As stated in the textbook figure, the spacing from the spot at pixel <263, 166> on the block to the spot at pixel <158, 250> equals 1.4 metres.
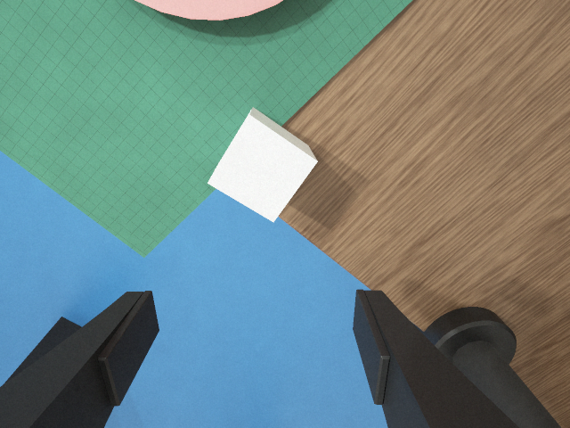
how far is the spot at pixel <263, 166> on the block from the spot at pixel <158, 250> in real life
1.4 metres
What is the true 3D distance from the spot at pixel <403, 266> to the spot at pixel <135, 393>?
2.087 metres
